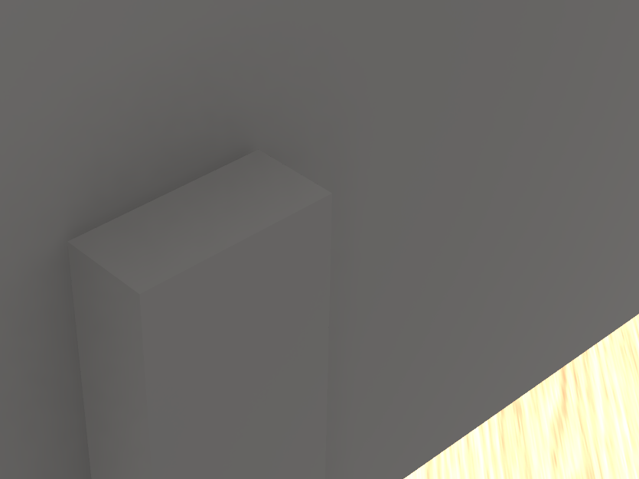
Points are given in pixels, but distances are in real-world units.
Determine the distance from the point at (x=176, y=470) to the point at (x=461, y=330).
14.3 cm

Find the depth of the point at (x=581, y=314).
51.4 cm

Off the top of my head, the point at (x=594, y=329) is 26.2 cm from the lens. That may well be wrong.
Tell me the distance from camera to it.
52.7 cm

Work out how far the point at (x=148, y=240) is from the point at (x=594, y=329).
24.6 cm

